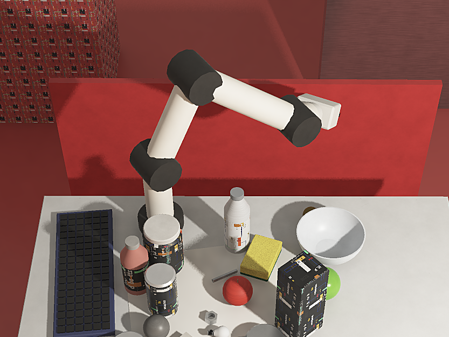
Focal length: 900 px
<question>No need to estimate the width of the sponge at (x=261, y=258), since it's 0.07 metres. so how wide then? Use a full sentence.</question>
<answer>The span of the sponge at (x=261, y=258) from edge to edge is 0.07 metres.</answer>
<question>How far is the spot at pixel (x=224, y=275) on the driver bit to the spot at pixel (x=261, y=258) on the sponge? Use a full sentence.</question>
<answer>The direct distance between the spot at pixel (x=224, y=275) on the driver bit and the spot at pixel (x=261, y=258) on the sponge works out to 0.09 metres.</answer>
